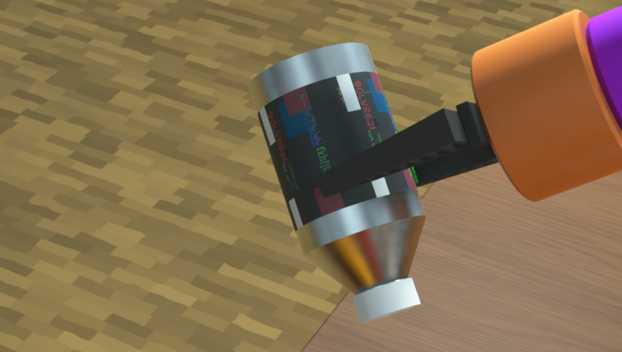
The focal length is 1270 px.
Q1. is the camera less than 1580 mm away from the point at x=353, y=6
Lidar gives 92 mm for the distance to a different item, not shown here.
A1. No.

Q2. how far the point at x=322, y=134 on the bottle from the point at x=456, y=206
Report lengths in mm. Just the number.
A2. 251

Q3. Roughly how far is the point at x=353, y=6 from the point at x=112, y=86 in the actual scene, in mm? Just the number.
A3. 495

